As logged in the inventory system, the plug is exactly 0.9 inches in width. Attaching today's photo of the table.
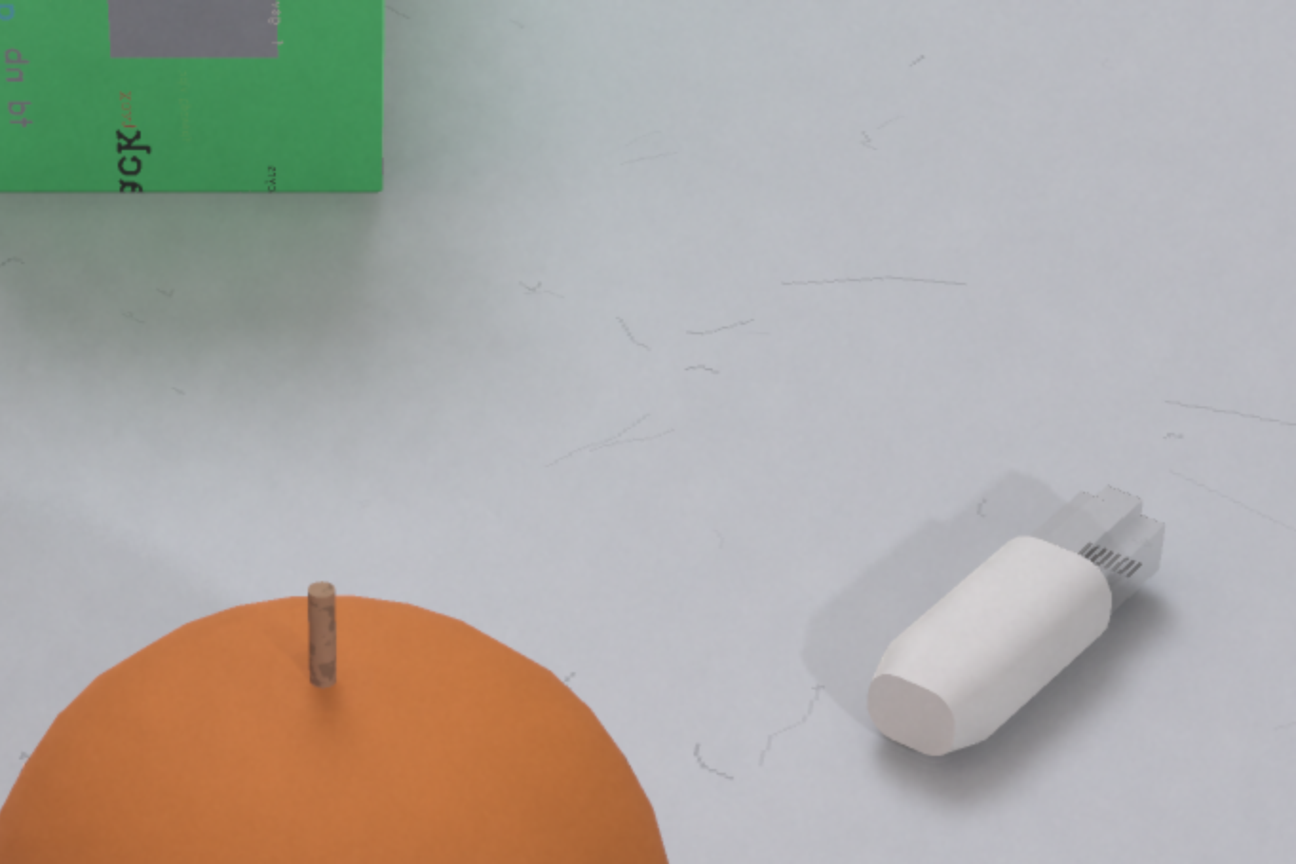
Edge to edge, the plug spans 0.9 inches.
